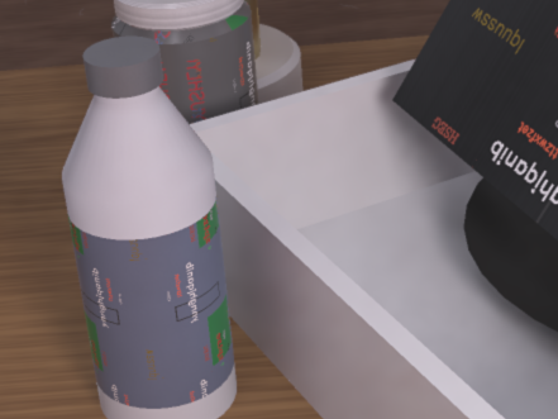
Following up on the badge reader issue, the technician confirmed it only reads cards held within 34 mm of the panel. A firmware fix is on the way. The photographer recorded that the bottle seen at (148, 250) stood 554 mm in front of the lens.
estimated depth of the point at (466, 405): 484 mm.
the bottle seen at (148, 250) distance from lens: 554 mm.
